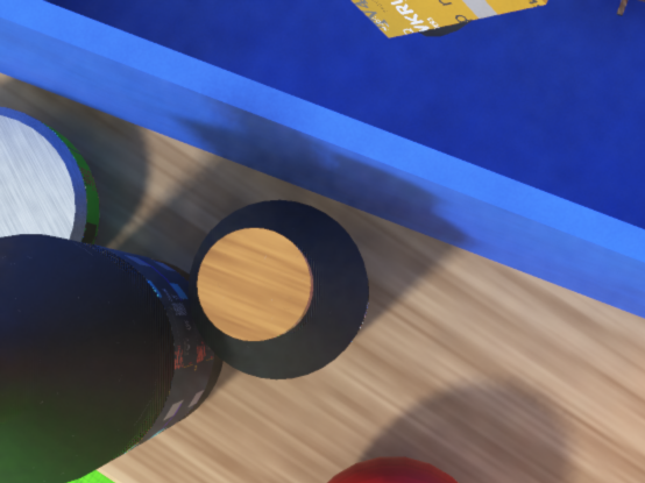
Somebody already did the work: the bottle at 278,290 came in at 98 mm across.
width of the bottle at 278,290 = 98 mm.
